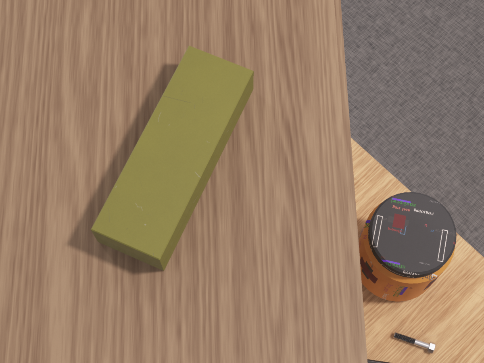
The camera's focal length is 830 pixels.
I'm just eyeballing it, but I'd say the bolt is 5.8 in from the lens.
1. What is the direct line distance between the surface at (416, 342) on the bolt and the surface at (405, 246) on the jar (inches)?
My estimate is 4.7 in.
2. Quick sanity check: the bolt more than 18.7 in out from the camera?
Yes.
